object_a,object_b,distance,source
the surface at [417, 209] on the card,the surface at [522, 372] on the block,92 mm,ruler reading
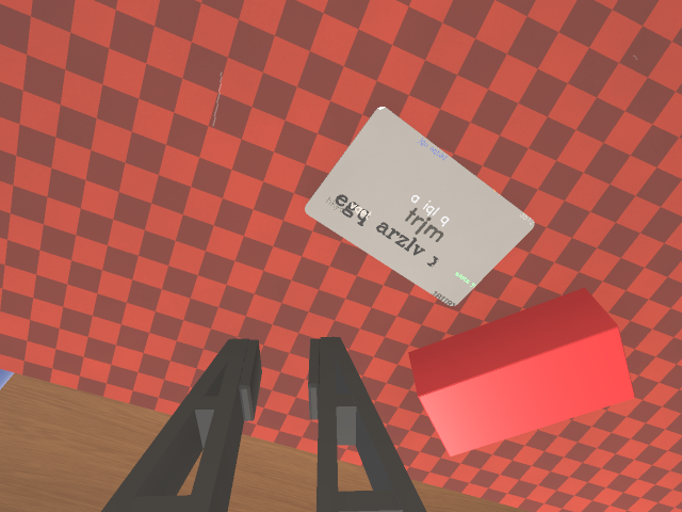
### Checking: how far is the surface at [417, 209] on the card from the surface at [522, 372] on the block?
92 mm.

